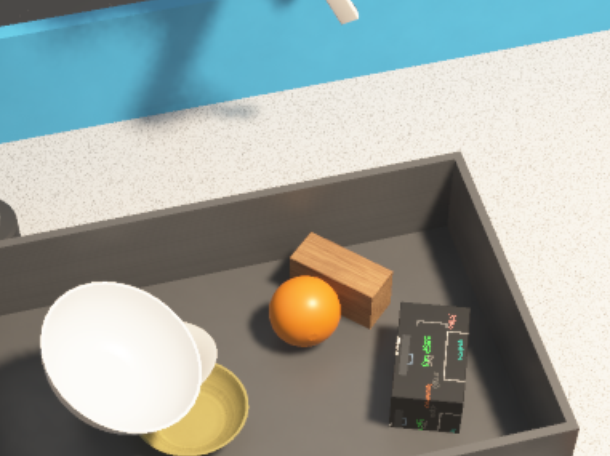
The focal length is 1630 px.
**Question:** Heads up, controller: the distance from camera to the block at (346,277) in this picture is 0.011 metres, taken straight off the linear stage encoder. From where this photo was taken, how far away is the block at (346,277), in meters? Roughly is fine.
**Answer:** It looks closer to 1.9 metres, so I'd double-check that 0.011 metres.

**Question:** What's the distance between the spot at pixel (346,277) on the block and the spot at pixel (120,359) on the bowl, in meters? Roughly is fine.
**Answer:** 0.3 metres

